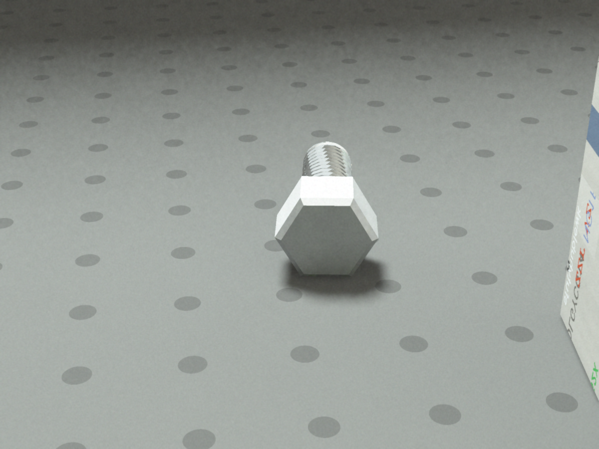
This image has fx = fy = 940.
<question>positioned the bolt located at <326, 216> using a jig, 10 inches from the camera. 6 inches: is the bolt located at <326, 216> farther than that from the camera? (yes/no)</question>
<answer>Yes</answer>
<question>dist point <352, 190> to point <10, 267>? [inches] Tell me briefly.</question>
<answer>I get 4 inches.</answer>
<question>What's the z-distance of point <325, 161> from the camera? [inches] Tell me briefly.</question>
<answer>It's 11 inches away.</answer>
